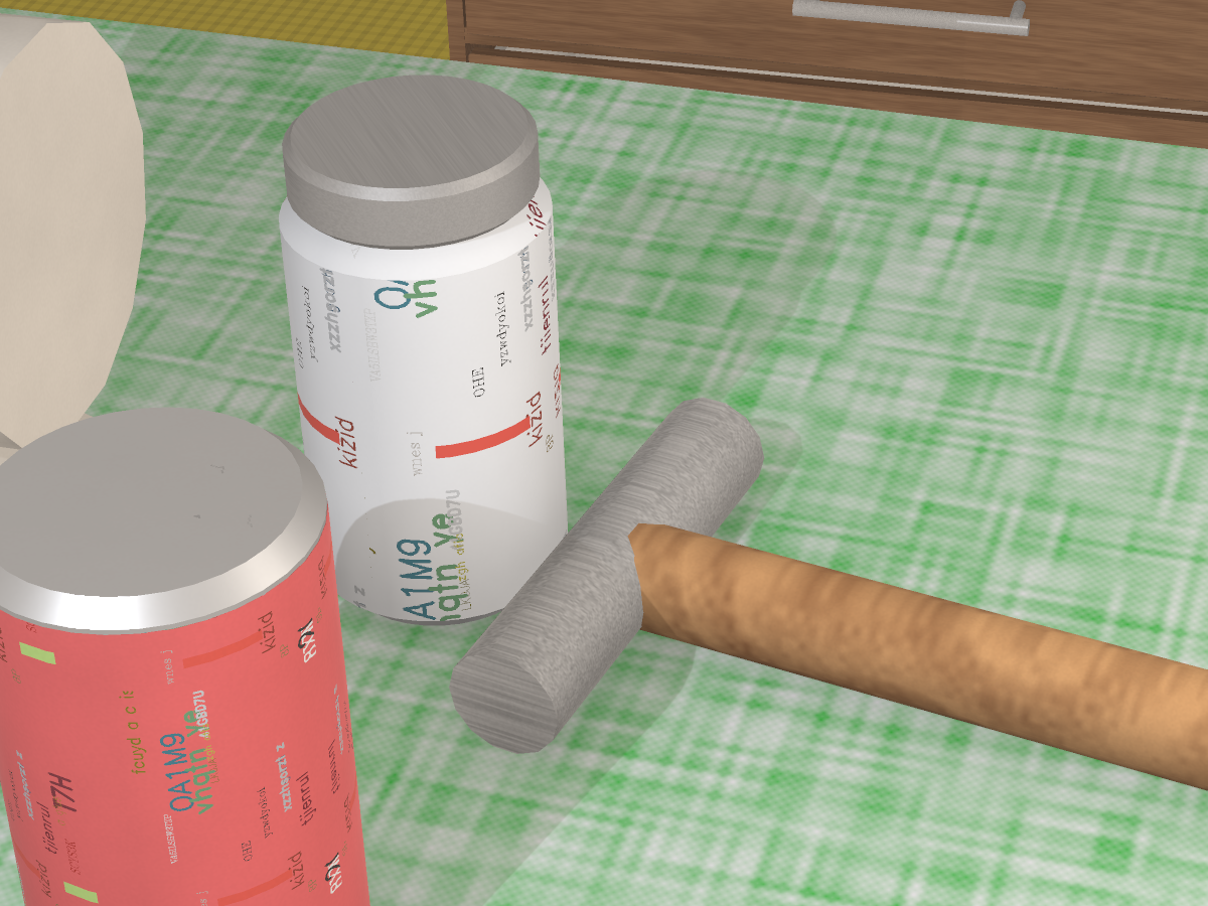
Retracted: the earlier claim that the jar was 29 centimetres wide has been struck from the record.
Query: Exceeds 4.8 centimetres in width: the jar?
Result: Yes
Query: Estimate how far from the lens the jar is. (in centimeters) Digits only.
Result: 63
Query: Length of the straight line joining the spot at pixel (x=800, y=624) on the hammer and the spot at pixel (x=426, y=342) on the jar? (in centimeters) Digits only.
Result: 10.4
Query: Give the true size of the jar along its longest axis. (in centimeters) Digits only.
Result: 12.6
